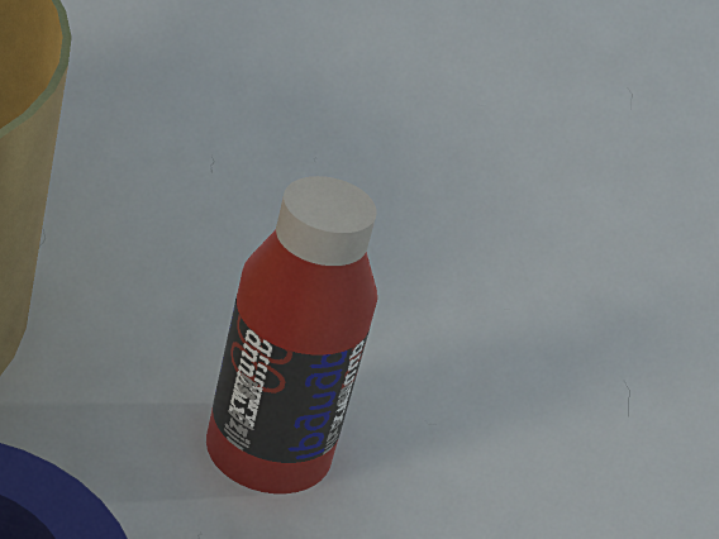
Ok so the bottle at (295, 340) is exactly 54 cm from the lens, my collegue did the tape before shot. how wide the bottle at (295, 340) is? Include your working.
Depth ≈ 54.0 cm (your figure)
Opposite edges: (232, 318), (363, 351)
Apparent size = sqrt((363 - 232)^2 + (351 - 318)^2) = 135 px
Focal length ≈ 1660 px
Actual size = depth * apparent size / focal length = 54.0 * 135 / 1660 = 4.4 cm
